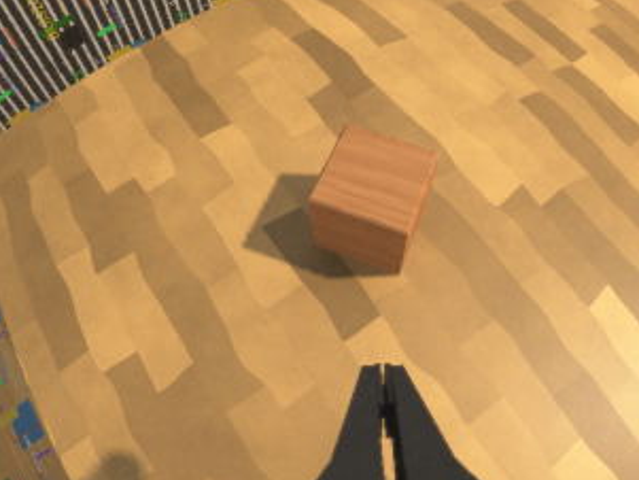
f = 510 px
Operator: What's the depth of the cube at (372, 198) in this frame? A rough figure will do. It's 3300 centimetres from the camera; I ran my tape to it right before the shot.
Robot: It looks closer to 26 centimetres, so I'd double-check that 3300 centimetres.
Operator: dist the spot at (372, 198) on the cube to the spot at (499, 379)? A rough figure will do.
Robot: 13 centimetres
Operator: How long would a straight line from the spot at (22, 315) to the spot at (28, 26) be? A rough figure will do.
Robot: 44 centimetres
